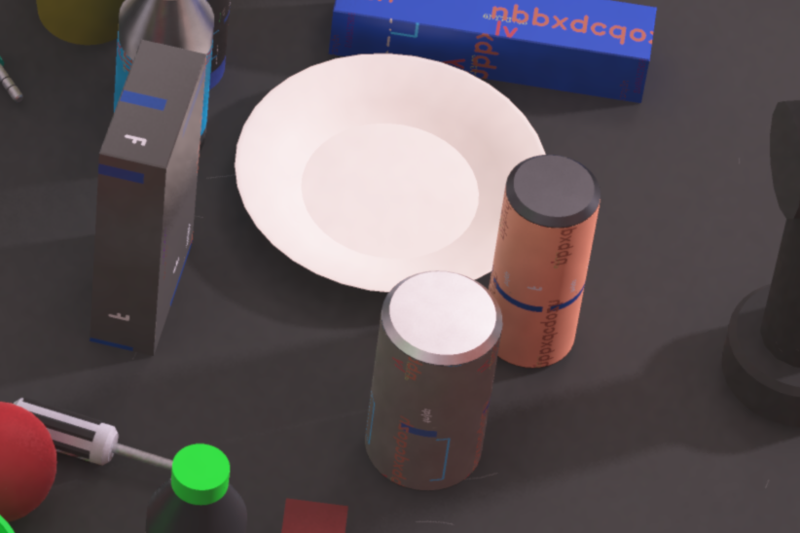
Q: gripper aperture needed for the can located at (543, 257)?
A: About 0.05 meters
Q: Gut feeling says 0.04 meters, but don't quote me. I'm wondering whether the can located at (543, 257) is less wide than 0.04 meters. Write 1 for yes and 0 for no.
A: 0
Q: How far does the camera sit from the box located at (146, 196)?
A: About 2.37 meters
